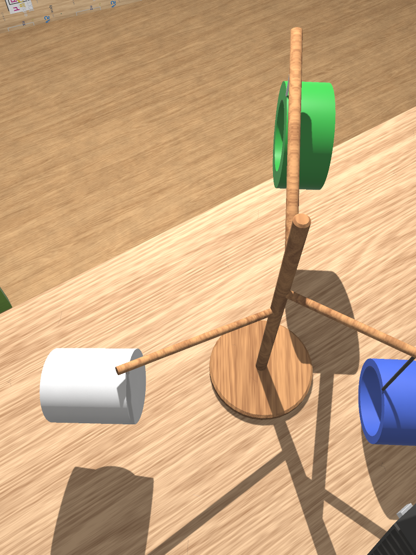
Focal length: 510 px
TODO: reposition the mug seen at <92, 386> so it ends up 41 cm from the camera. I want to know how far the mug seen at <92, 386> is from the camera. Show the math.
True size ≈ 6.9 cm
Edge pixels: (92, 348), (92, 422)
Size in pixels = 422 - 348 = 74 px
Distance = focal length · true size / size in pixels = 510 · 6.9 / 74 = 47.6 cm
